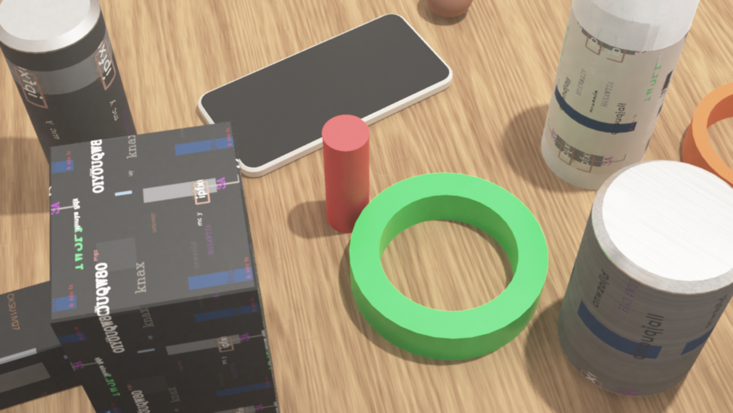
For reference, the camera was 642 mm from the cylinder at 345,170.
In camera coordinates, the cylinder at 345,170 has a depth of 642 mm.
